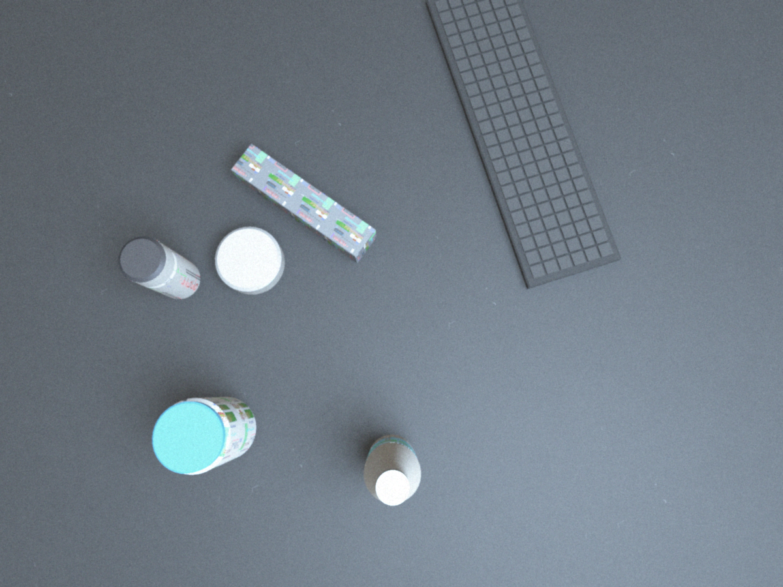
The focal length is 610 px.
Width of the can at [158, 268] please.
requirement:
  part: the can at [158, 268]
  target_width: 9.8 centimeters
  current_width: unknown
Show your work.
Depth: about 68.7 cm
Endpoints: (151, 288), (168, 248)
Span in the image = sqrt((168 - 151)^2 + (288 - 248)^2) = 43 px
True span = depth * span in the image / focal length = 68.7 * 43 / 610 = 4.8 cm
